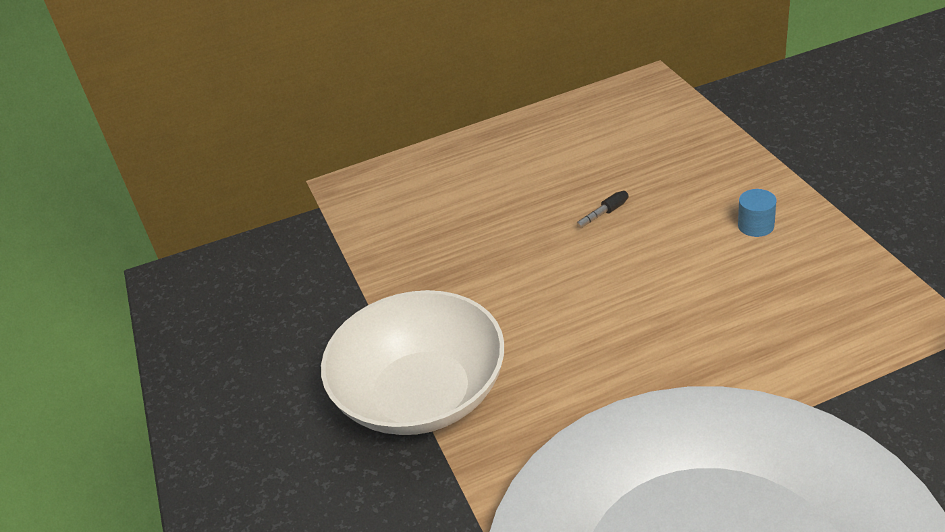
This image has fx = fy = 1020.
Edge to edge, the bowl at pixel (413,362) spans 12 cm.
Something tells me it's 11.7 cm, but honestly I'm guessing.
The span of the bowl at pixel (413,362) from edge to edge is 12 cm.
